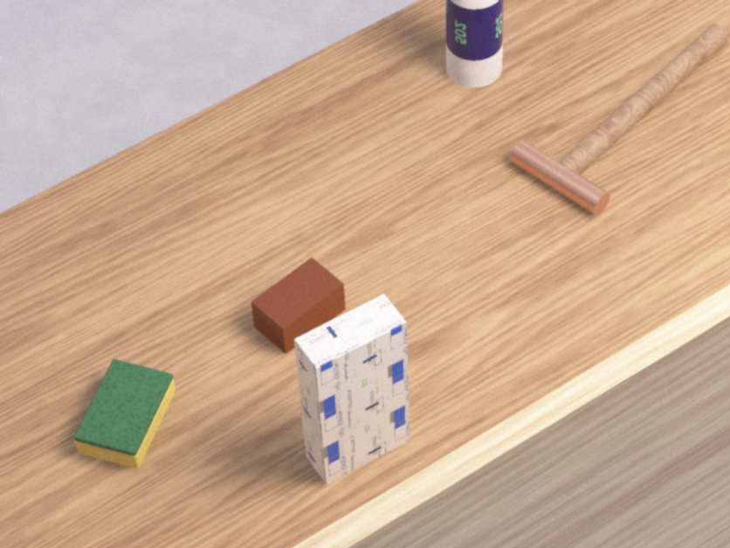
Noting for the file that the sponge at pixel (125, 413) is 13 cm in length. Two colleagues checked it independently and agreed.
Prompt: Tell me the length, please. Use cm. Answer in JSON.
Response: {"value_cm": 13}

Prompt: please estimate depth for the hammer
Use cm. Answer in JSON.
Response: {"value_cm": 289}

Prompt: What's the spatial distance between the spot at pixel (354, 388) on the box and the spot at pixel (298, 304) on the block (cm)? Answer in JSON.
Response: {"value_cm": 25}

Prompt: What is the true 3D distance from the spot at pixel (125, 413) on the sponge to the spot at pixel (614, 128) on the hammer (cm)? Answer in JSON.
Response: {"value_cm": 78}

